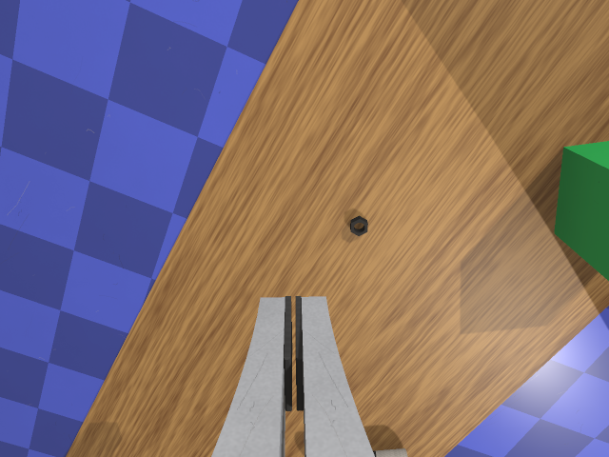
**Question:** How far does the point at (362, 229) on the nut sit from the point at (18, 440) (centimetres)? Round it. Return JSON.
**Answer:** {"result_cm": 32}

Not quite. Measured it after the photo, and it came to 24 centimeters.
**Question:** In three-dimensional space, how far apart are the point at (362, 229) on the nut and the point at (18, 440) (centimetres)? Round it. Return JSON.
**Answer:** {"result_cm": 24}

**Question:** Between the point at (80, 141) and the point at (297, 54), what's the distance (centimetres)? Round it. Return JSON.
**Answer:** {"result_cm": 10}

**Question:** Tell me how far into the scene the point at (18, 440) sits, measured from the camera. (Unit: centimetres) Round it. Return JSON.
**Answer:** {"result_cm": 25}

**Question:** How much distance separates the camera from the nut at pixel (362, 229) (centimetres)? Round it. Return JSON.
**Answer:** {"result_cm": 19}

